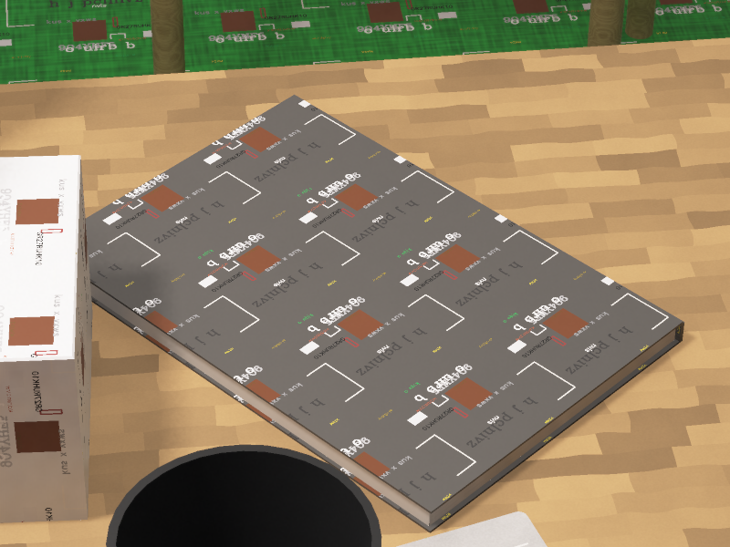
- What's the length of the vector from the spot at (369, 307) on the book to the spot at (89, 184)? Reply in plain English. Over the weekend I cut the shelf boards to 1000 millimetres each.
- Measured in 3D, the distance from the spot at (369, 307) on the book to the spot at (89, 184) is 147 millimetres.
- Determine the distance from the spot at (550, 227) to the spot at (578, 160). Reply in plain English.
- As the crow flies, the spot at (550, 227) to the spot at (578, 160) is 47 millimetres.
